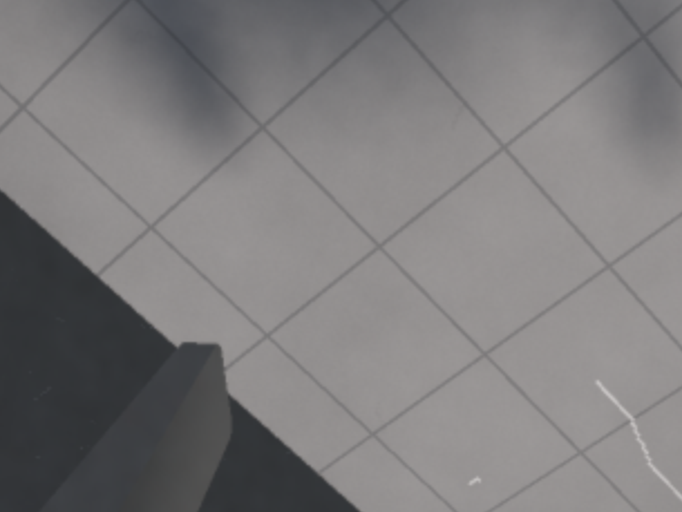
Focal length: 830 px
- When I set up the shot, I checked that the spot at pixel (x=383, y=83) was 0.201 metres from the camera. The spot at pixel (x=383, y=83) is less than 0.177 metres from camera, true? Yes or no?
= no
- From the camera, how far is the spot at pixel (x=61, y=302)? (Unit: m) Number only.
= 0.686
